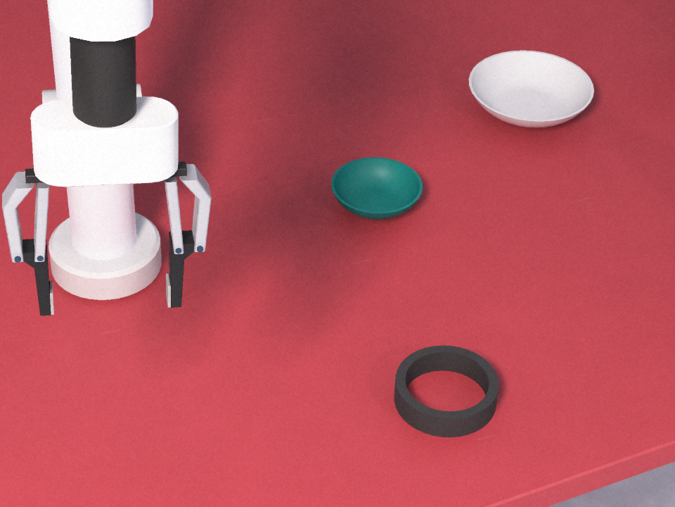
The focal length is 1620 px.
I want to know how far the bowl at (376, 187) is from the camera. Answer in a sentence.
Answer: The bowl at (376, 187) sits about 170.8 centimetres away.
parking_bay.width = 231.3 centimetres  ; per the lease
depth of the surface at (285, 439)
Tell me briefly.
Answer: Estimated at 143.3 centimetres.
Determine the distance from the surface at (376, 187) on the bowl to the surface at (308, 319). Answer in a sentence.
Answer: It's about 21.5 centimetres.
